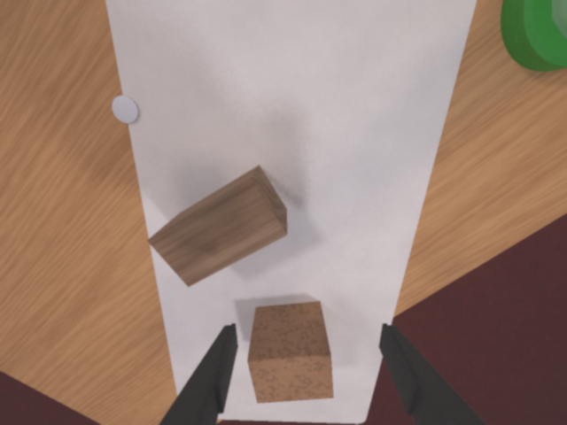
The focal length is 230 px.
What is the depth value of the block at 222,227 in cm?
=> 16 cm
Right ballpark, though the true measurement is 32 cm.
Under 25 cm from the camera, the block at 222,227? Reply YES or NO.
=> NO
